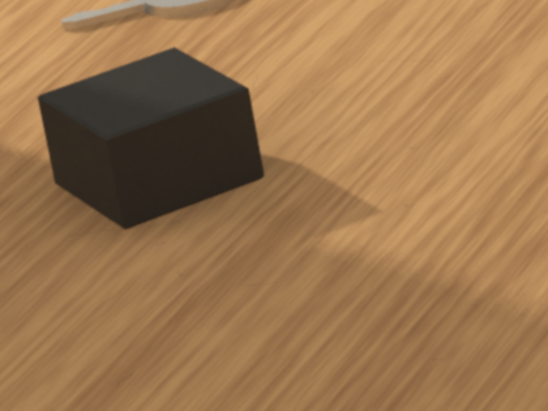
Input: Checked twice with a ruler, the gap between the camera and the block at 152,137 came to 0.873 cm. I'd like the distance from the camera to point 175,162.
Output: Around 0.878 m
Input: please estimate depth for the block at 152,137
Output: I think there's been a mix-up: it looks like 0.873 m, not 0.873 cm.
